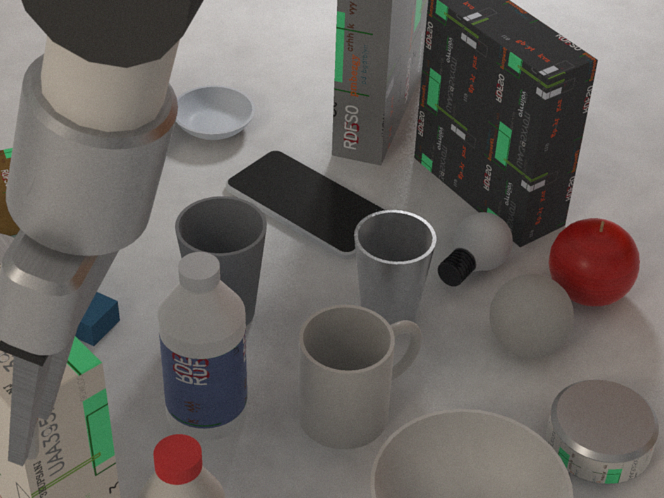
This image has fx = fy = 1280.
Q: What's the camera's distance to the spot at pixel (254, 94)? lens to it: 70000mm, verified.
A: About 1367mm, going by the photo. Is 70000mm a typo?
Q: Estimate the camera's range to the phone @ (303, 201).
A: 1224mm
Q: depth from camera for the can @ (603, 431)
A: 984mm
